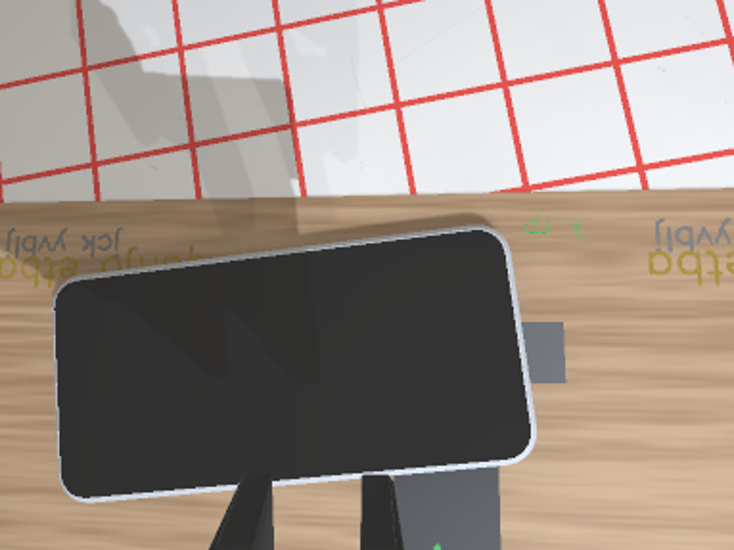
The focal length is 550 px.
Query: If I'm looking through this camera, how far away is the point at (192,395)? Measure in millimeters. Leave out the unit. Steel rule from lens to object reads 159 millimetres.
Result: 159
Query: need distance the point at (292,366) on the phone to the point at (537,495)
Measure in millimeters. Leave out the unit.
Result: 78
